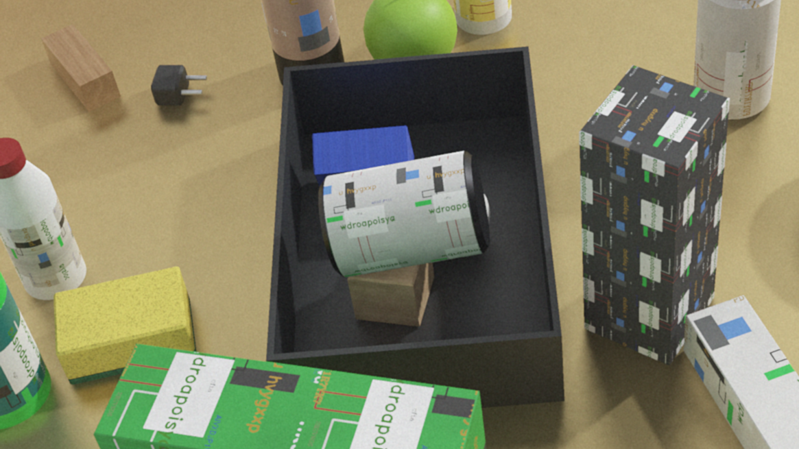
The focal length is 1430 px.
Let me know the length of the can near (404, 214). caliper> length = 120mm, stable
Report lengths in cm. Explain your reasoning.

True size ≈ 12.0 cm, as given
There's nothing to calculate: the length is 12.0 cm.
